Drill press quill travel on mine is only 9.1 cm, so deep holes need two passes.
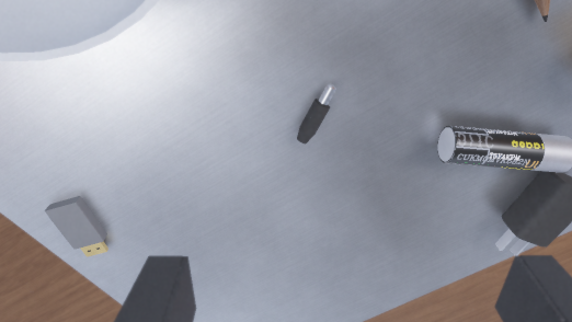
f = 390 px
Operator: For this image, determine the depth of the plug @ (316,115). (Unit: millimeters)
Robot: 201 mm.
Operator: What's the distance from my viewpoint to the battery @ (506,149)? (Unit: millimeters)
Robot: 203 mm.
